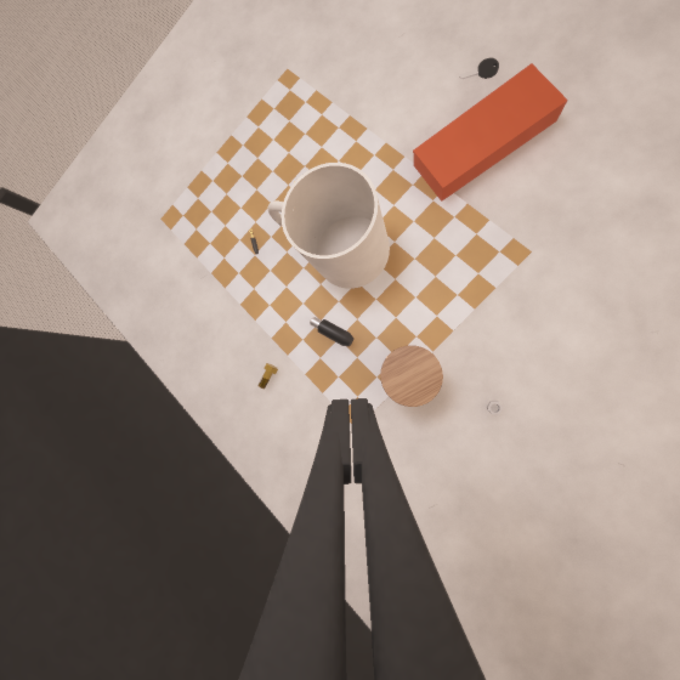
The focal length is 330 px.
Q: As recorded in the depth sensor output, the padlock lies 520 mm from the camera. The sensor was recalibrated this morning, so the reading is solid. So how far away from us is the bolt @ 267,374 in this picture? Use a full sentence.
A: Relative to the camera, the bolt @ 267,374 sits at a depth of 401 mm.
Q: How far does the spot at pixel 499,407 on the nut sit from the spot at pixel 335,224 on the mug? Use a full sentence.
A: Taking depth into account, the spot at pixel 335,224 on the mug and the spot at pixel 499,407 on the nut are 277 mm apart.
